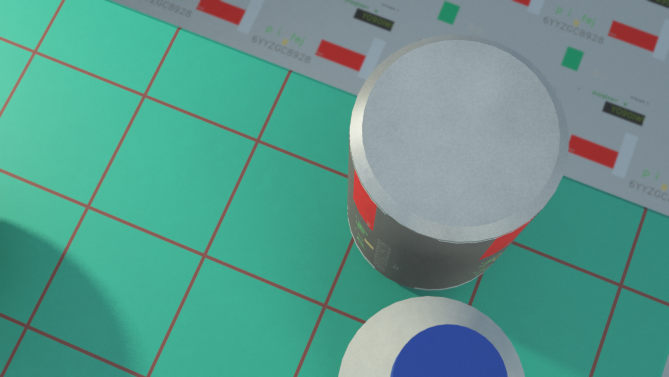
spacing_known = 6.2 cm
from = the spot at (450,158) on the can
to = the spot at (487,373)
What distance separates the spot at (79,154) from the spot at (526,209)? approx. 16.1 cm
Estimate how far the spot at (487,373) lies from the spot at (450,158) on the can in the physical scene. 6.2 cm
